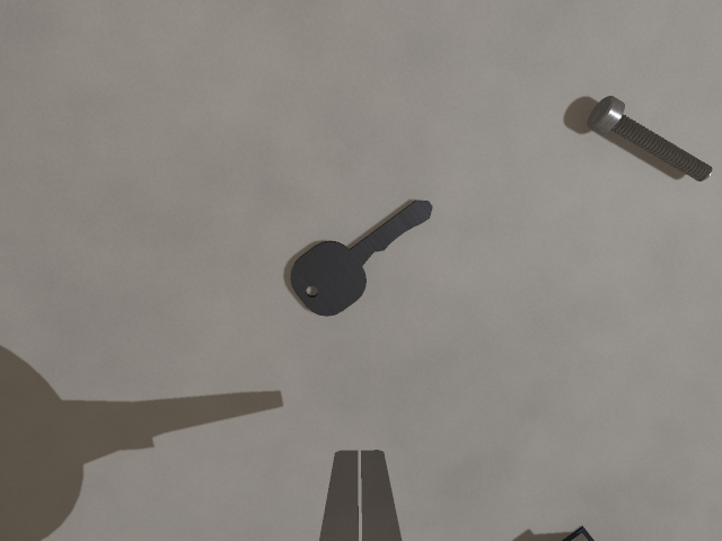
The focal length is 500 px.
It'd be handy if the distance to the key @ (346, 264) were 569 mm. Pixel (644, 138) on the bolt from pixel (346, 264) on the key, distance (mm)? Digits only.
104
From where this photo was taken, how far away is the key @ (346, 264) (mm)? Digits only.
167
